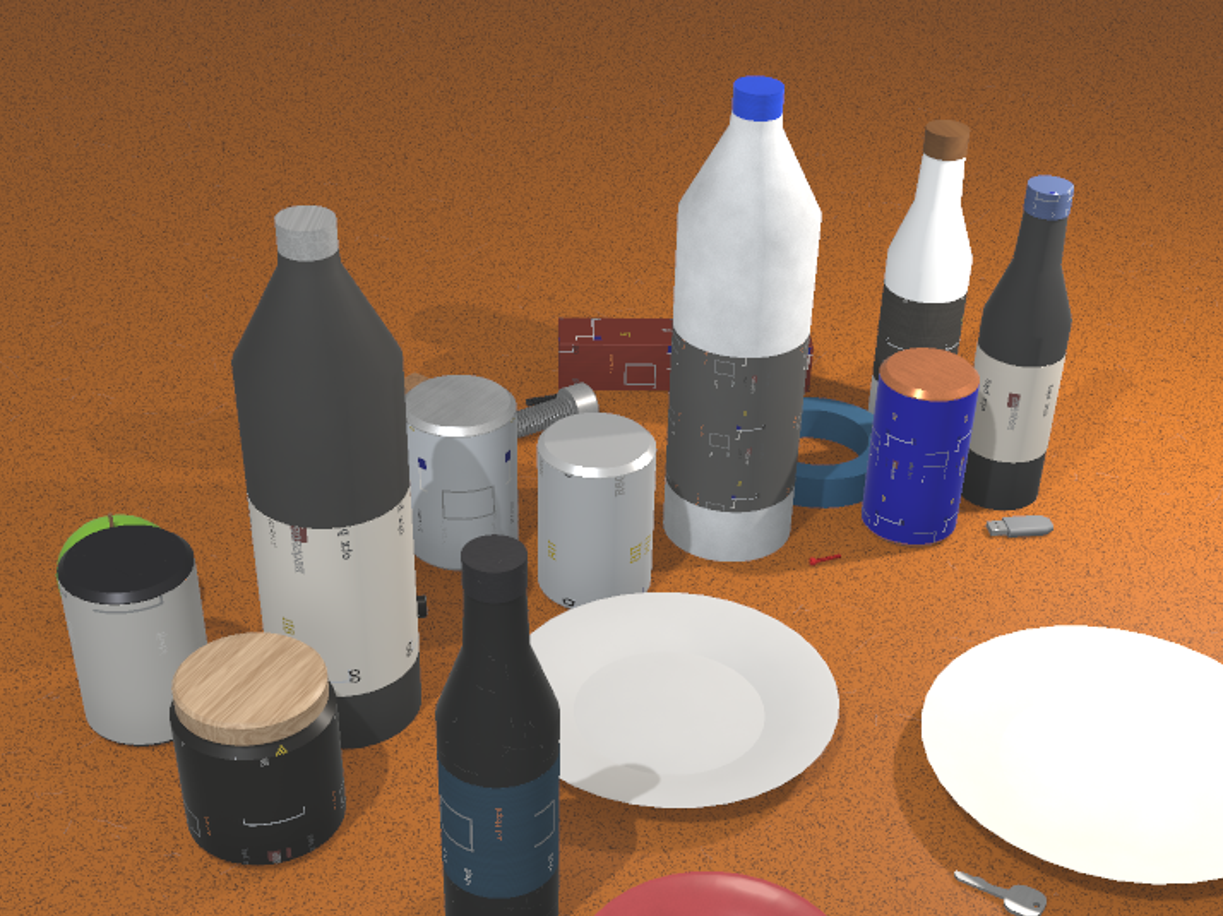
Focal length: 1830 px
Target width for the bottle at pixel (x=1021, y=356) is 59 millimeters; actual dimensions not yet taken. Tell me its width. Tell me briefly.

The bottle at pixel (x=1021, y=356): about 58 millimeters.

